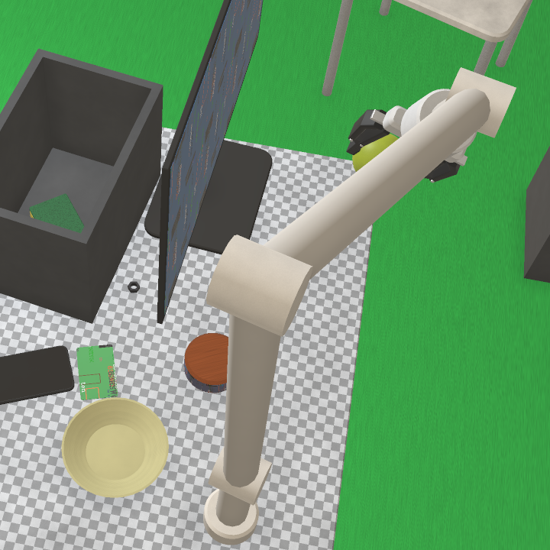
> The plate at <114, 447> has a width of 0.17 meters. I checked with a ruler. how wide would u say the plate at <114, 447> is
0.17 meters
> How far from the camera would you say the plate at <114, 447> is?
1.73 meters
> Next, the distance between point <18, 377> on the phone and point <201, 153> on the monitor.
0.49 meters
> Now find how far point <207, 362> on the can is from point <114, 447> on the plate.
0.21 meters
